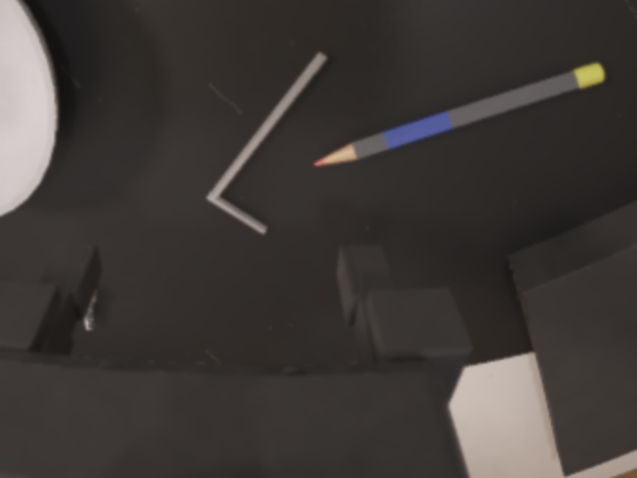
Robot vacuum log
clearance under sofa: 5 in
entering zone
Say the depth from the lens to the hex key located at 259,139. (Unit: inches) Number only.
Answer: 8
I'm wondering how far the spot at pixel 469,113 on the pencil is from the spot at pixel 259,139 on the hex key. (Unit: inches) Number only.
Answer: 3
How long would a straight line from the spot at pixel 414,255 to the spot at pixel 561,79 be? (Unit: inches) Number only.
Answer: 4
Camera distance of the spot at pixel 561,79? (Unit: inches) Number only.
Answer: 7
